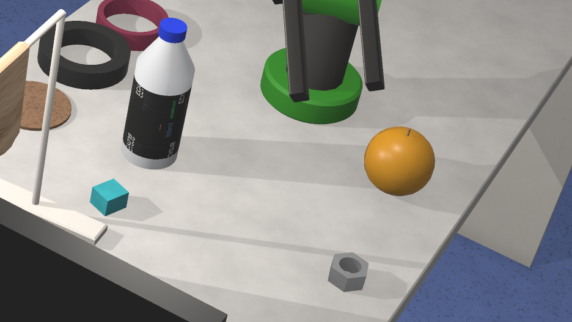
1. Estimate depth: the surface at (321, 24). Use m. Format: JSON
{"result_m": 1.79}
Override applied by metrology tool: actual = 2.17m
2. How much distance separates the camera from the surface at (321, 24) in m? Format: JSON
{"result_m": 2.17}
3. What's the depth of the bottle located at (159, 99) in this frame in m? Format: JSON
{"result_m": 2}
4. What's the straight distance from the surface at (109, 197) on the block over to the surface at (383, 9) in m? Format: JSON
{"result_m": 0.76}
